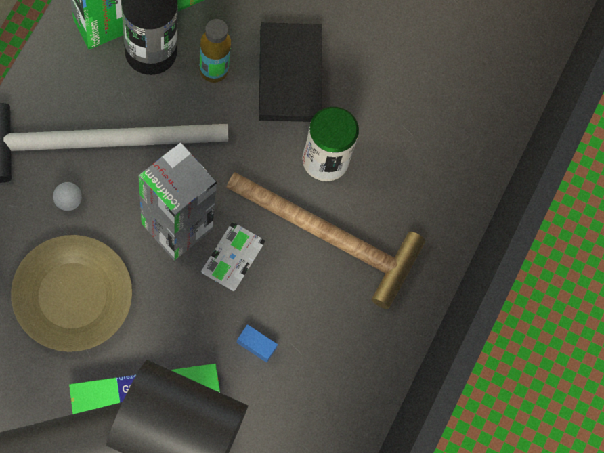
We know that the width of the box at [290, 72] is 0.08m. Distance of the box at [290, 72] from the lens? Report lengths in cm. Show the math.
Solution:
Physical size ≈ 8.0 cm (from the question)
Edges: (259, 71), (321, 72)
Size in the image = √((321 − 259)² + (72 − 71)²) = 62 px
Focal length ≈ 1470 px
Depth = focal length × physical size ÷ size in the image = 1470 × 8.0 ÷ 62 = 189.7 cm
